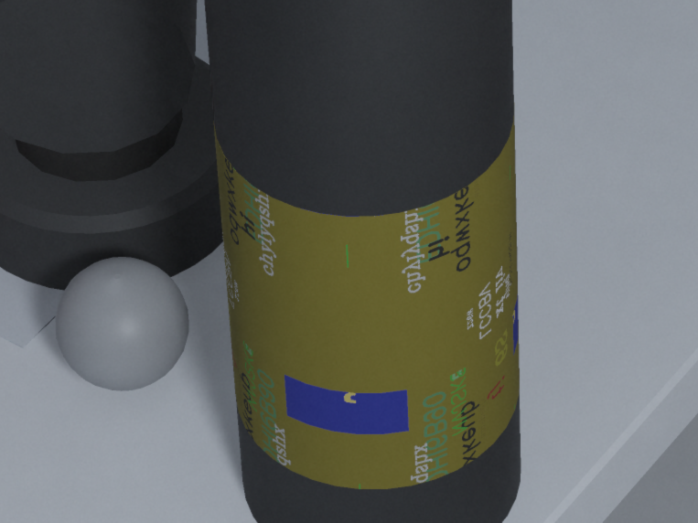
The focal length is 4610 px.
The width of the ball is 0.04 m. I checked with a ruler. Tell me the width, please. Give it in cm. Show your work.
Physical size = 4.0 cm (your figure)
So the width is 4.0 cm.
